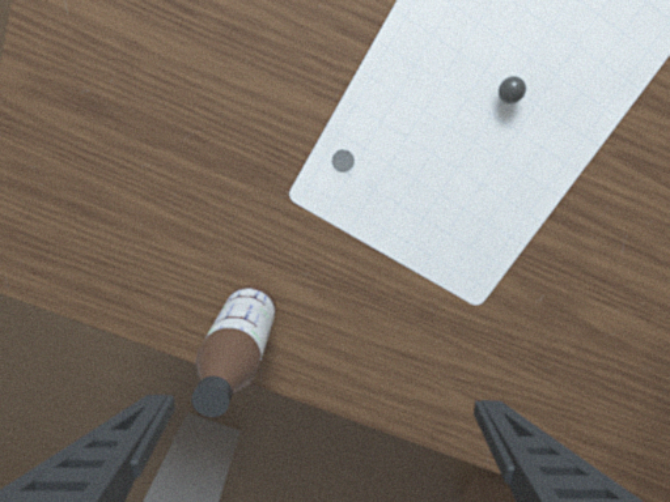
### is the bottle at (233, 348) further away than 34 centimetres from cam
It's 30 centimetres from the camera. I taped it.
no

